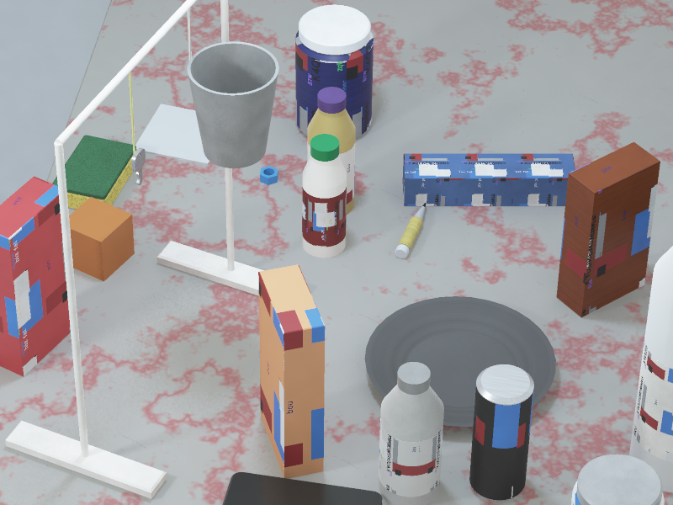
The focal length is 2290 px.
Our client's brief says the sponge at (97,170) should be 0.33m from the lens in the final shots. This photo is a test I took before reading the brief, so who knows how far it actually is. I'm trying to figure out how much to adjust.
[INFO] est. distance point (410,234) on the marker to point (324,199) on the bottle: 0.12m
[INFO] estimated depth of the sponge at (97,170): 2.49m
